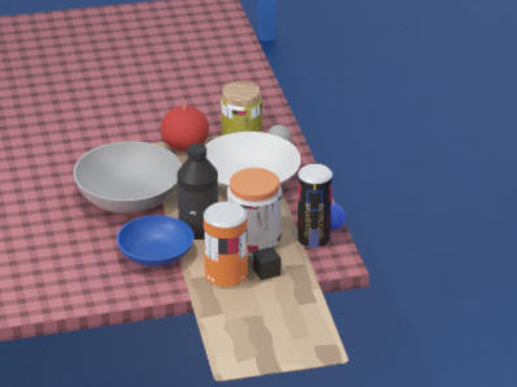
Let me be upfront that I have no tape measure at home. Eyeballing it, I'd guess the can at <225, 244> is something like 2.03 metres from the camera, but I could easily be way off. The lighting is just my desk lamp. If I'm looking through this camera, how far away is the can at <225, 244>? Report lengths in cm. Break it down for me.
True size ~ 13.3 cm
Opposite edges: (225, 202), (225, 287)
Size in the image = 287 - 202 = 85 px
Focal length ~ 1840 px
Depth = focal length * true size / size in the image = 1840 * 13.3 / 85 = 287.9 cm
